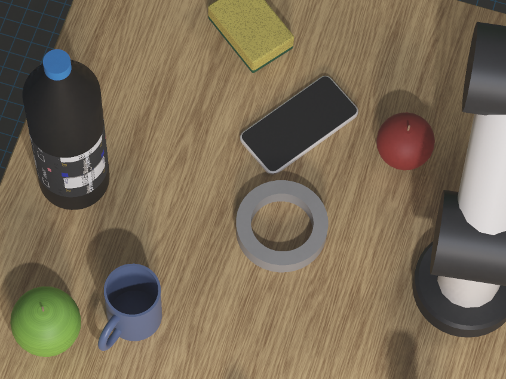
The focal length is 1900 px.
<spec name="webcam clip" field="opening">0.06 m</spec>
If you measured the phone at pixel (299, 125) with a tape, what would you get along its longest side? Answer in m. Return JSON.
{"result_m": 0.14}

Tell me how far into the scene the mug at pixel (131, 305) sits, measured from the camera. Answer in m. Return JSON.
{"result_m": 2.28}

